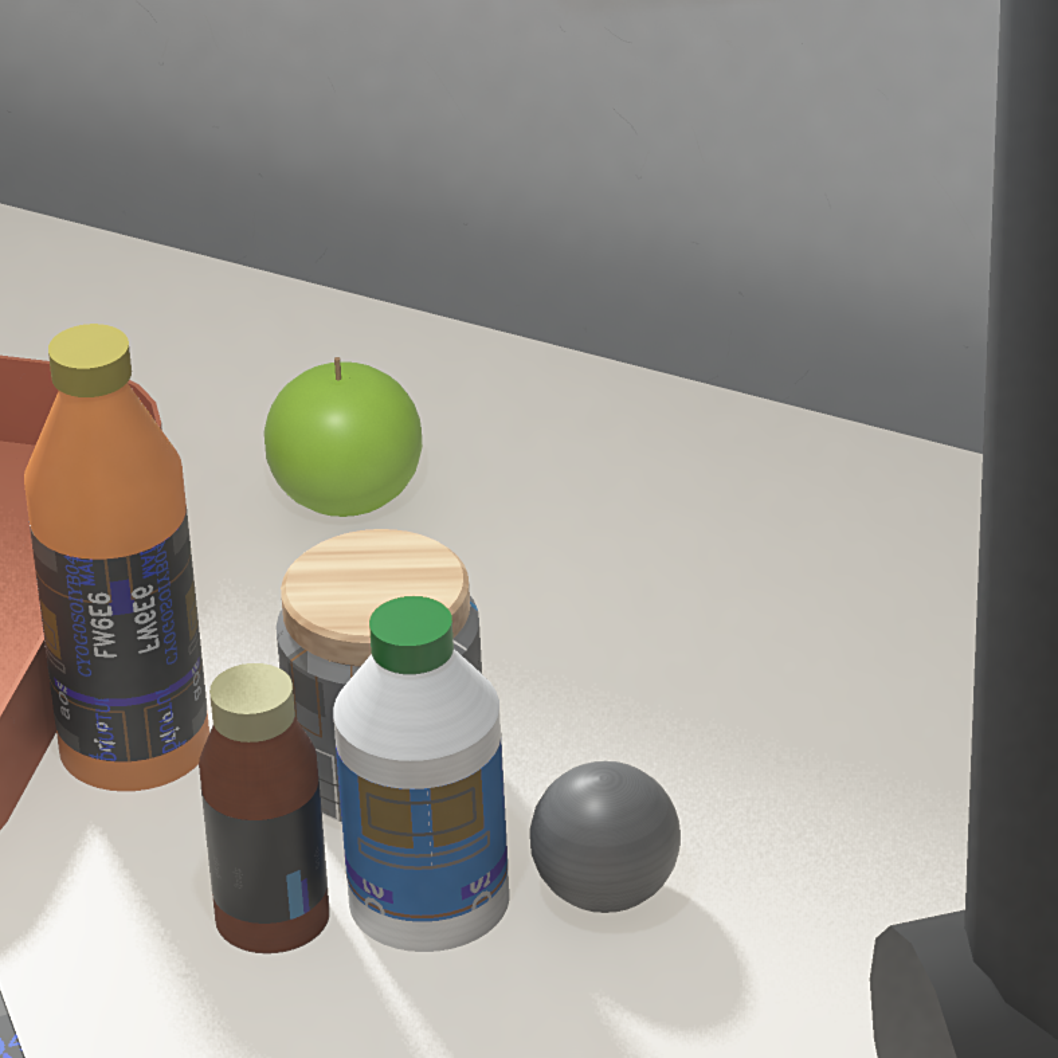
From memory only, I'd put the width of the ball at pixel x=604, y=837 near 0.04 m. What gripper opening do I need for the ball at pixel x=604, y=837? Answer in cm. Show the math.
Distance from the camera ≈ 163.4 cm
Endpoints: (531, 837), (680, 837)
Size in the image = 680 - 531 = 149 px
Focal length ≈ 4400 px
Real size = distance from the camera × size in the image / focal length = 163.4 × 149 / 4400 = 5.5 cm
